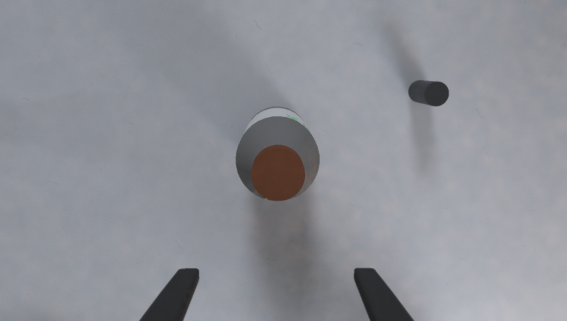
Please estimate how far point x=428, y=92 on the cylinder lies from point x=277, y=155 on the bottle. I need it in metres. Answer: 0.15 m
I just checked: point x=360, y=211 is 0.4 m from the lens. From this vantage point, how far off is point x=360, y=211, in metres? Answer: 0.4 m
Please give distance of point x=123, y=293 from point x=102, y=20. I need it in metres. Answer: 0.238 m
